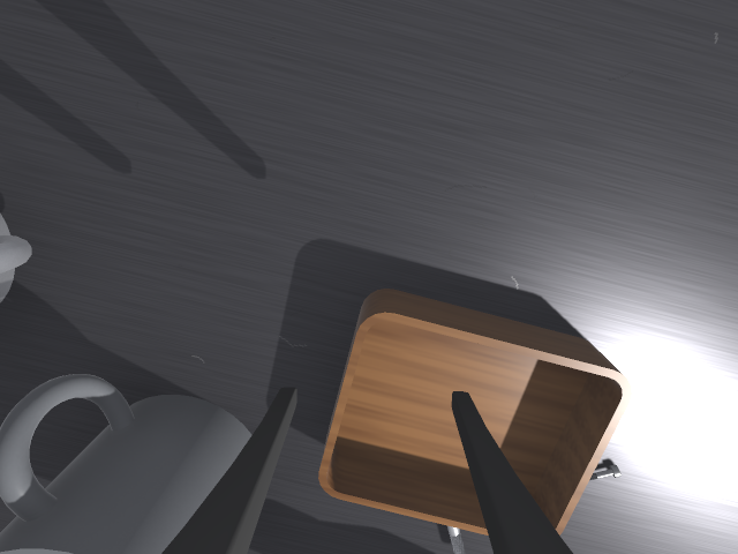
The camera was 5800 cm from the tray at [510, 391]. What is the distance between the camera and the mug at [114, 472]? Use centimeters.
16.5 cm
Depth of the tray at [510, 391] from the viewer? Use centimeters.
Roughly 20.4 cm. The 5800 cm figure must have the wrong number or unit.
